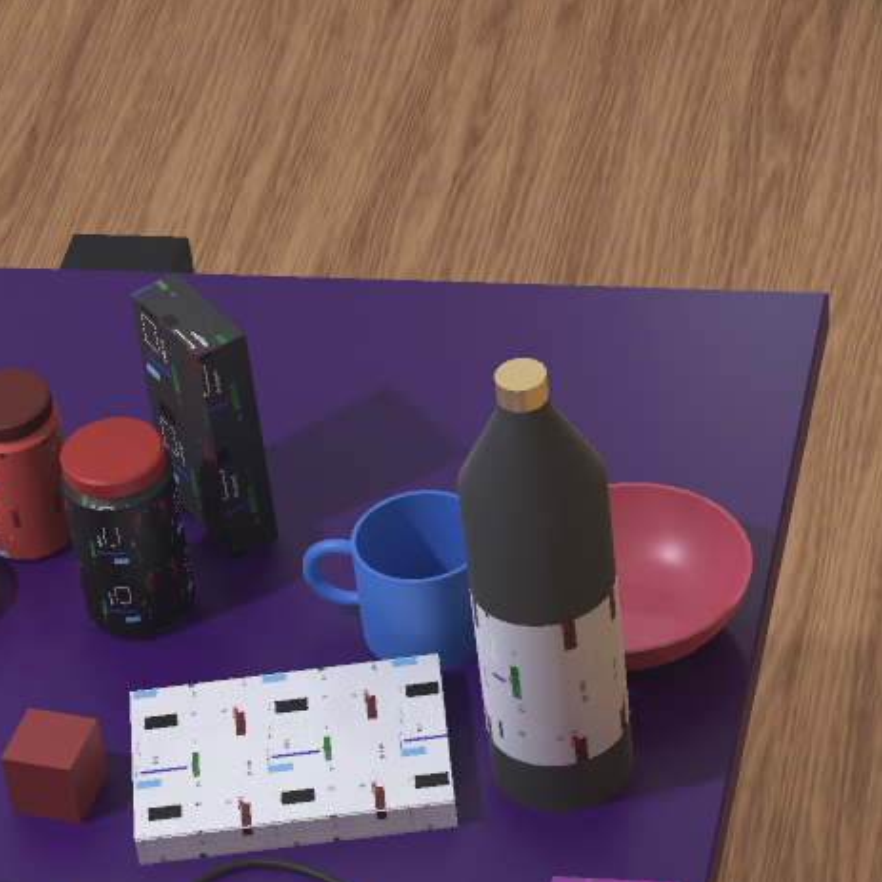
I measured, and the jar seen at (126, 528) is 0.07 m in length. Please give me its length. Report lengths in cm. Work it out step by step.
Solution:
Physical size = 7.0 cm (given)
There's nothing to calculate: the length is 7.0 cm.
